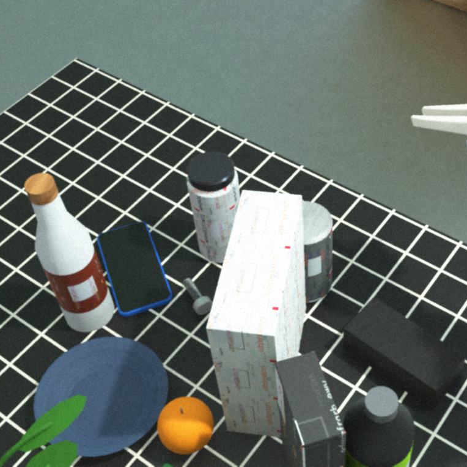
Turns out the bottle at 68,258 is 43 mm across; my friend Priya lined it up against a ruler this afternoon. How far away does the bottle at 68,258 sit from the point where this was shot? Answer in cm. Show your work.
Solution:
Actual size = 4.3 cm (your figure)
Edges: (40, 261), (91, 242)
Size in the image = √((91 − 40)² + (261 − 242)²) = 54 px
Focal length ≈ 800 px
Depth = focal length × actual size ÷ size in the image = 800 × 4.3 ÷ 54 = 63.7 cm
